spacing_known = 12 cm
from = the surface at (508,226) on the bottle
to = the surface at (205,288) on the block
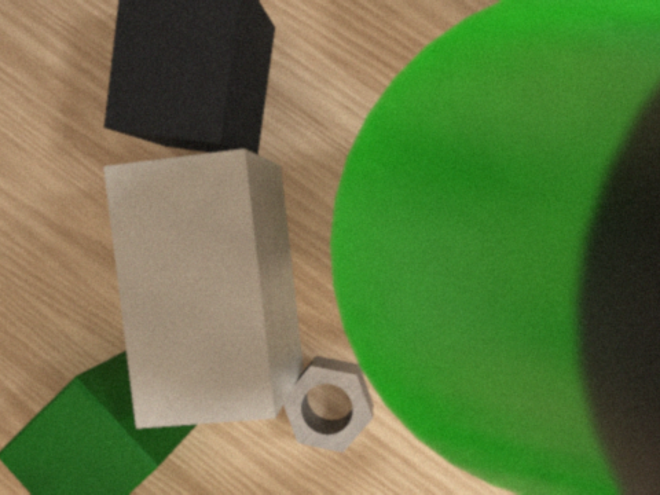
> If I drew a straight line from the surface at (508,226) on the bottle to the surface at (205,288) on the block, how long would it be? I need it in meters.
0.12
